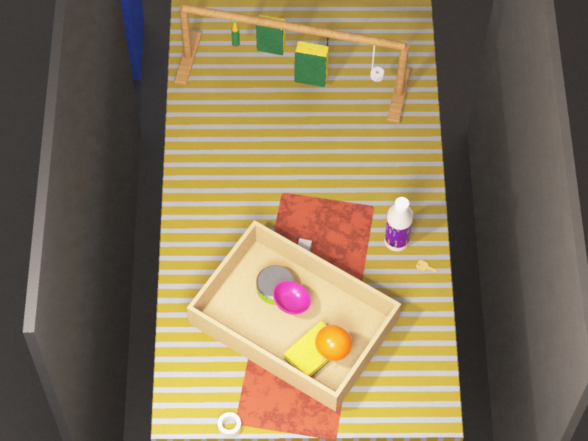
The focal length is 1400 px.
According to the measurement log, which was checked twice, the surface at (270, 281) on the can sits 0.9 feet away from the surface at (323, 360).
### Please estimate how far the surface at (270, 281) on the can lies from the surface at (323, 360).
0.9 feet

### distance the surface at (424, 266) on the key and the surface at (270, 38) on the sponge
2.7 feet

